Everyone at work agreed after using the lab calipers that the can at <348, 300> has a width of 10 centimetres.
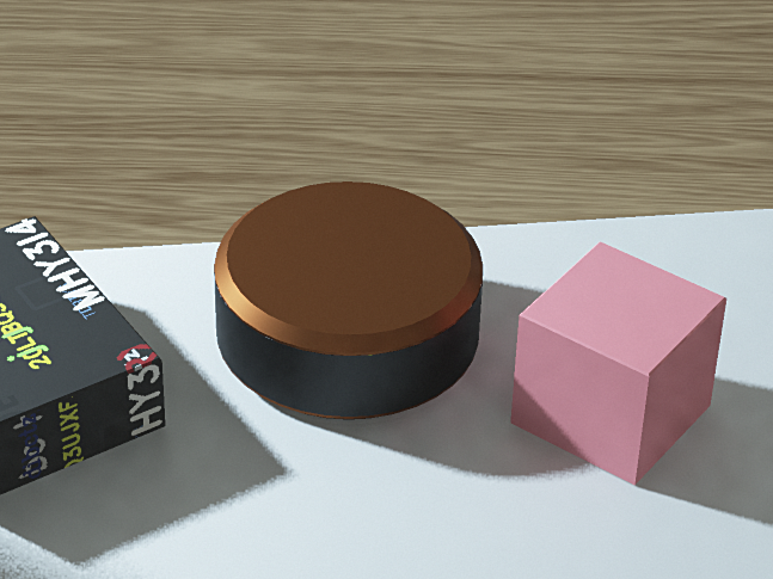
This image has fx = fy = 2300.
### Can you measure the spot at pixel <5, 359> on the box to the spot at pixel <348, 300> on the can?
12.9 centimetres

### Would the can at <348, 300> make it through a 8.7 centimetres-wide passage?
no

